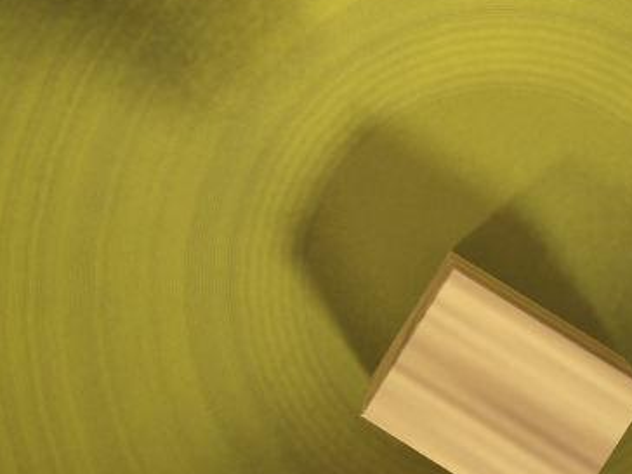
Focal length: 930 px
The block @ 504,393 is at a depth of 15.1 centimetres.
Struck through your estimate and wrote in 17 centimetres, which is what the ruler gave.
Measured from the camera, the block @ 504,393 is 17 centimetres away.
